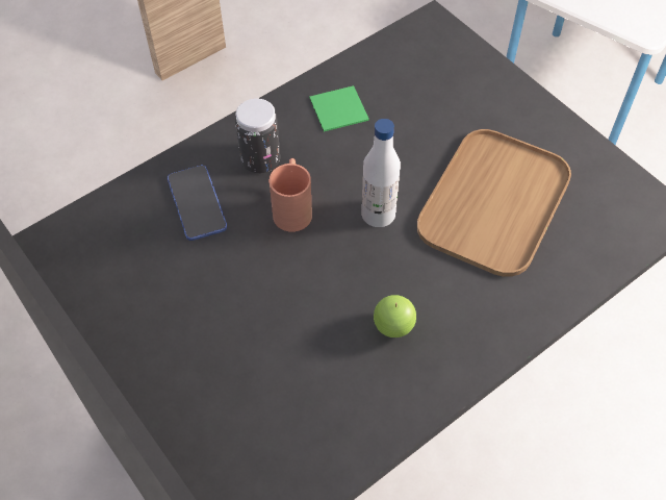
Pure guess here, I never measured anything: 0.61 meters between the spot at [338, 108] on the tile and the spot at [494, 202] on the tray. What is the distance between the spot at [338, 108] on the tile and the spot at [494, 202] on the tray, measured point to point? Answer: Somewhere around 0.35 meters.
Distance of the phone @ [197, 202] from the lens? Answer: I'd estimate 1.55 meters.
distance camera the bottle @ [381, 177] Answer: Estimated at 1.41 meters.
